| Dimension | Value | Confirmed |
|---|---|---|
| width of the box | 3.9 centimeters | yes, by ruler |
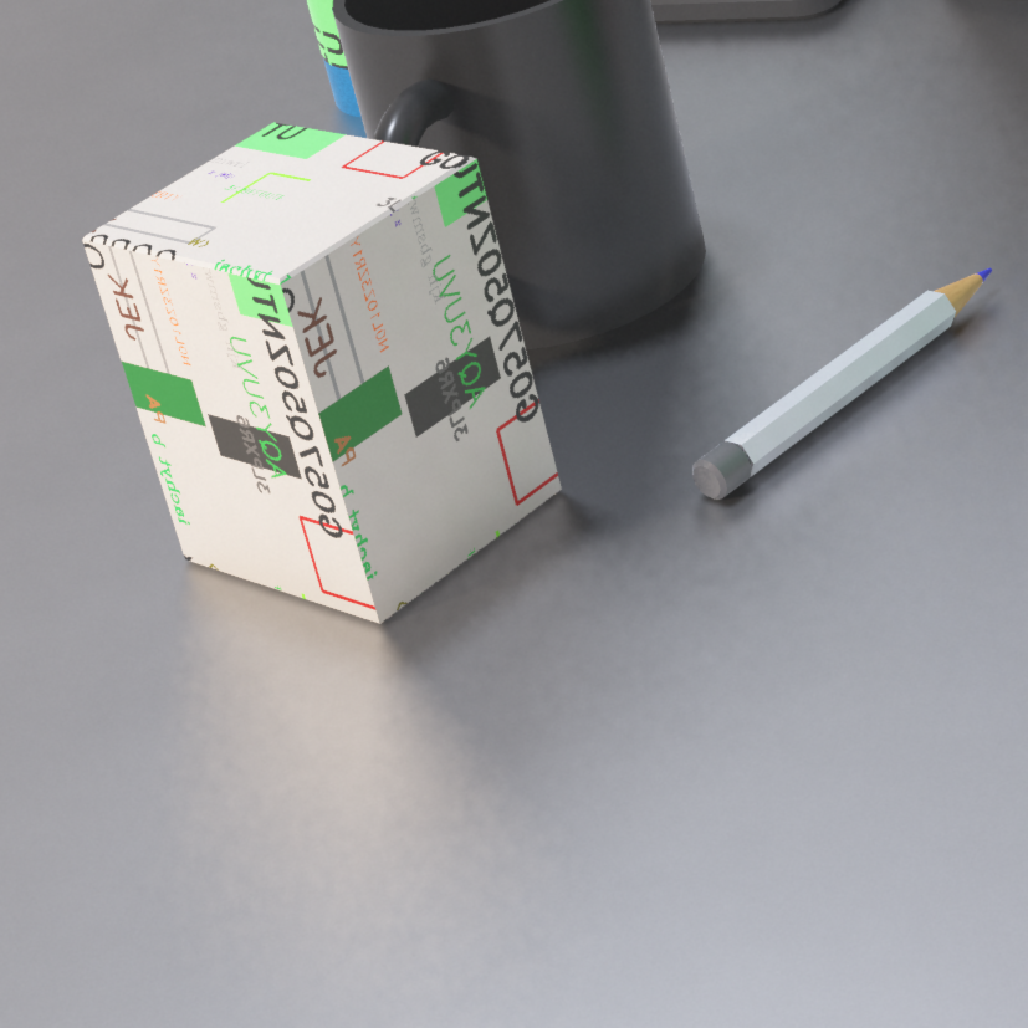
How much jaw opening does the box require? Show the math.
True span ≈ 3.9 cm, as given
No estimate is needed, so the answer is 3.9 cm.
